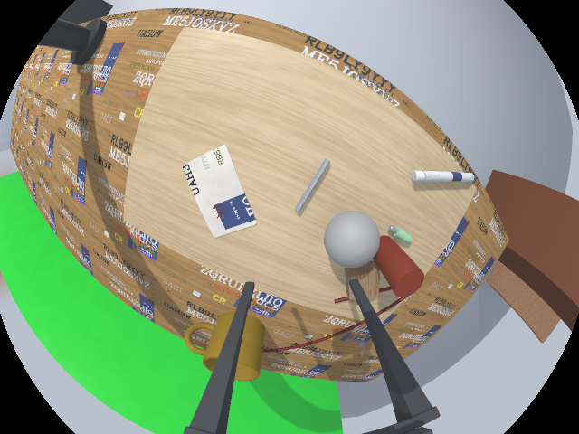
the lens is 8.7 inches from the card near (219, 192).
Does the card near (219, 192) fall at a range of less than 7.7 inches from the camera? Nope.
